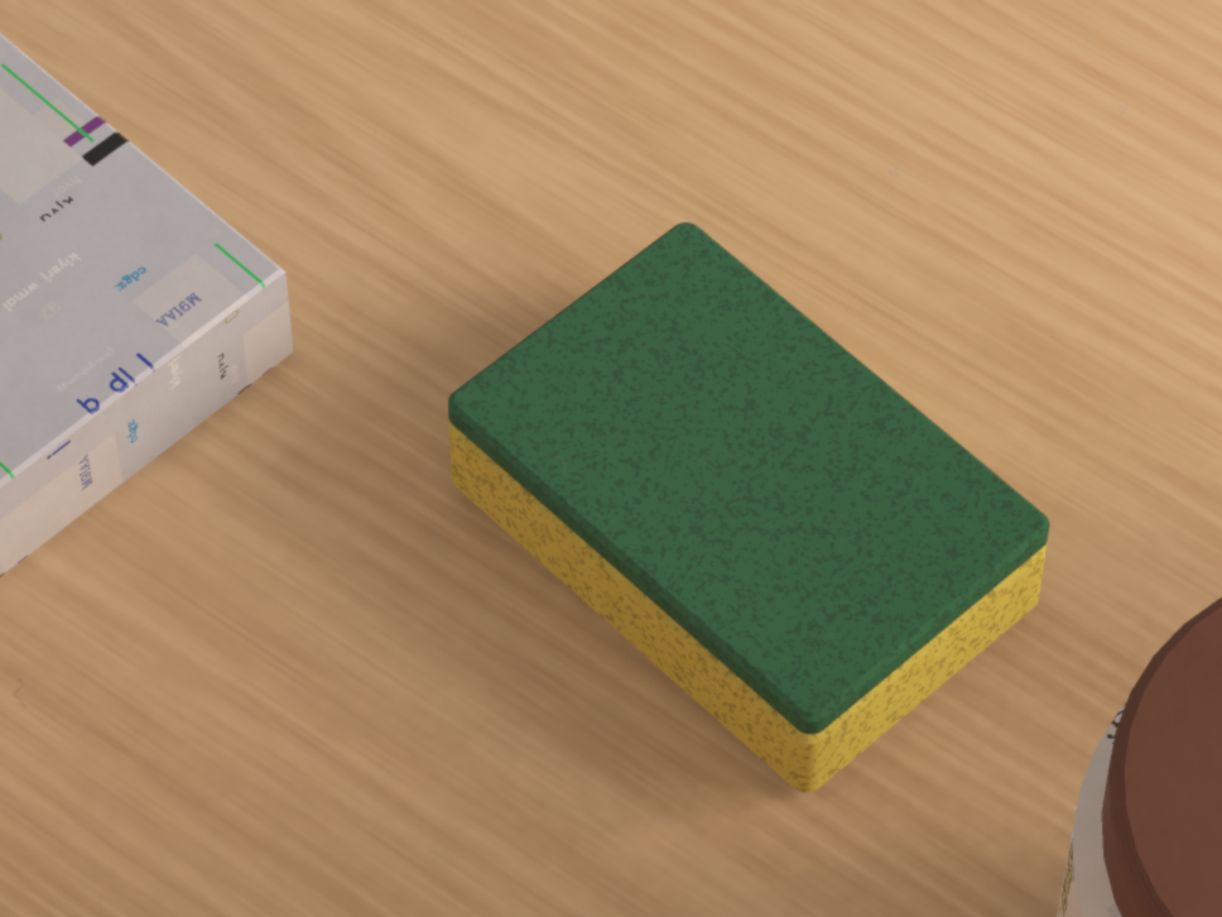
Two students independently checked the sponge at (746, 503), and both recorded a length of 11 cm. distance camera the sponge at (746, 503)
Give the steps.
Actual span ≈ 11.0 cm (given)
Edges: (548, 321), (949, 678)
Span in pixels = √((949 − 548)² + (678 − 321)²) = 537 px
Focal length ≈ 4400 px
Depth = focal length × actual span / span in pixels = 4400 × 11.0 / 537 = 90.1 cm
